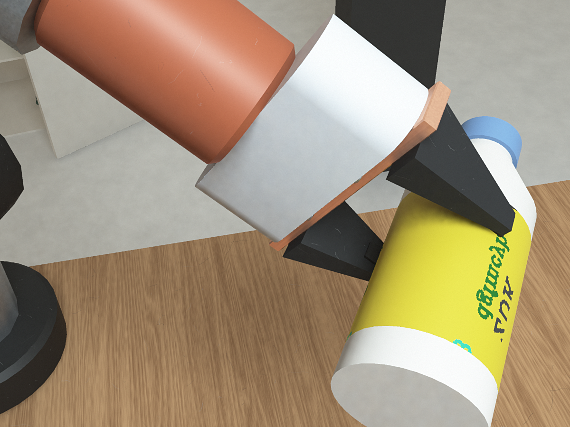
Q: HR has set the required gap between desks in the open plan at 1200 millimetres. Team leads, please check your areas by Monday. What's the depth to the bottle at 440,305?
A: 237 millimetres
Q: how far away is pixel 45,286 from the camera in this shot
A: 484 millimetres
